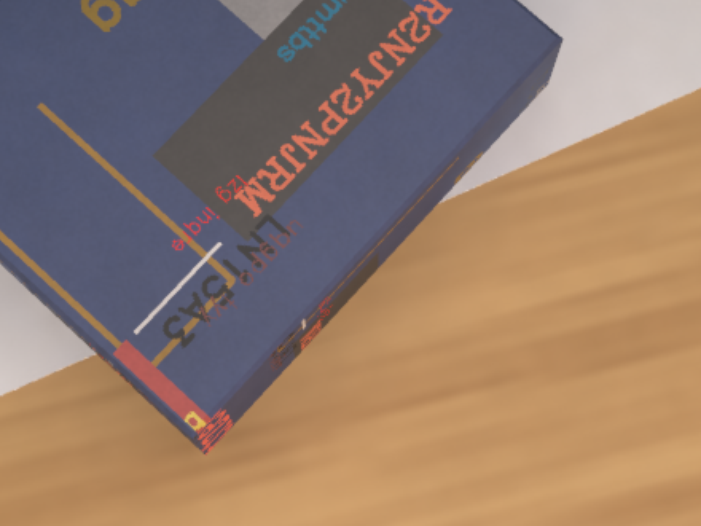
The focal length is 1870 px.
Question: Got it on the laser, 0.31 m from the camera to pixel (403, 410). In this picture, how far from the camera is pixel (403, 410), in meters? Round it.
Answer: 0.31 m.

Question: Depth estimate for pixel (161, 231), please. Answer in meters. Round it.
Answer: 0.29 m.

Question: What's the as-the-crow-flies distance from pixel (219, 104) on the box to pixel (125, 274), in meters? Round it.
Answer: 0.03 m.

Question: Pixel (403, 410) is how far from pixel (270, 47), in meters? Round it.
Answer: 0.06 m.

